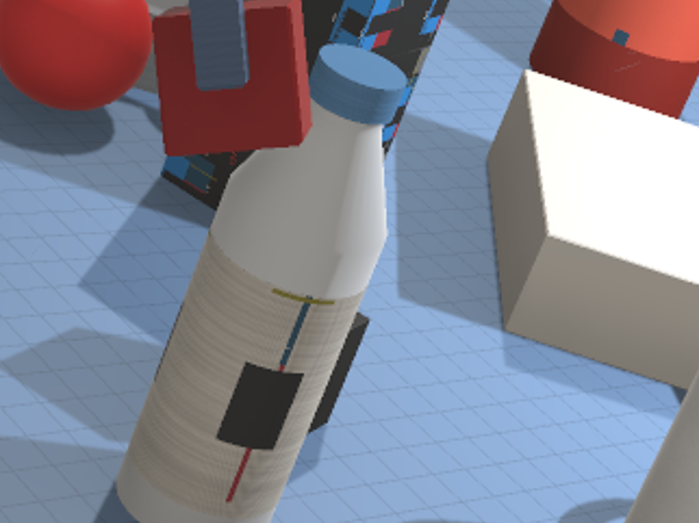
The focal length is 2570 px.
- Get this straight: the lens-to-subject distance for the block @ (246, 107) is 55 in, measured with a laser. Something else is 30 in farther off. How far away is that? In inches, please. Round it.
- 85 in
